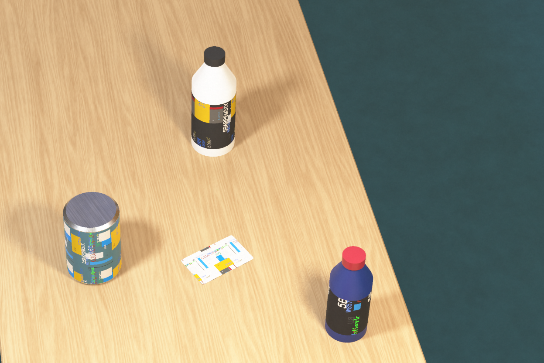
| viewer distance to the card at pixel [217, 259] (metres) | 2.1 |
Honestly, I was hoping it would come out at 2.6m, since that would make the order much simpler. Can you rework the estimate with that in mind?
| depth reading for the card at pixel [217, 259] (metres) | 2.1 |
